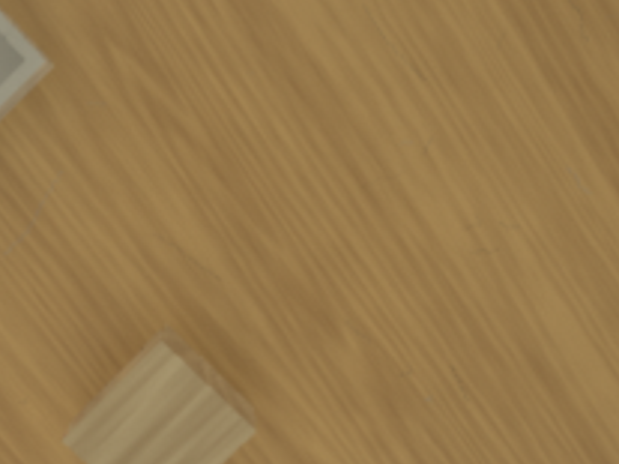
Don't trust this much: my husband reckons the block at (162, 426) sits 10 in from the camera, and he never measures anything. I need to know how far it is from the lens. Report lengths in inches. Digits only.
8.1
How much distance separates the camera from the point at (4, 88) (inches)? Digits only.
8
